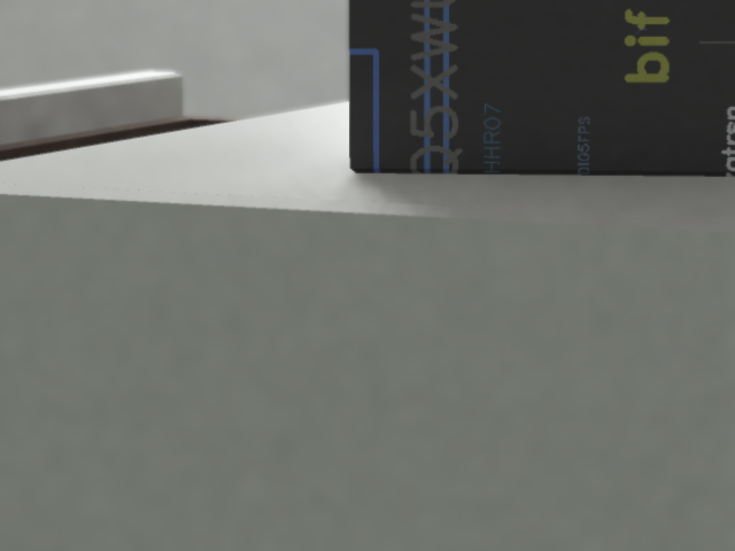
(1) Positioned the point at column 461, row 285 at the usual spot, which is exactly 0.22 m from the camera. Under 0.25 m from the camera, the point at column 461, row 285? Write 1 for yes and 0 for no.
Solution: 1
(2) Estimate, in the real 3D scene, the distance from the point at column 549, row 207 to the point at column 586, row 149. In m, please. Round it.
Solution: 0.03
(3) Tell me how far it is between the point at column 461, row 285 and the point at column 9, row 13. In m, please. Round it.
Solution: 2.23
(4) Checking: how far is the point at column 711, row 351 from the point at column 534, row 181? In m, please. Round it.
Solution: 0.04
